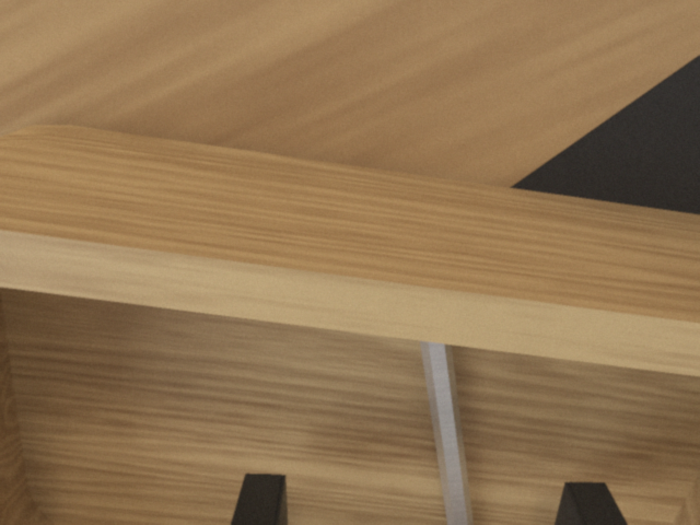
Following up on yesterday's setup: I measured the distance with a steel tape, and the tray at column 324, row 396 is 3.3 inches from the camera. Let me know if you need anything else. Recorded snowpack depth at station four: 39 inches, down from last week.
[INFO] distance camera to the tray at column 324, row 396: 3.3 inches
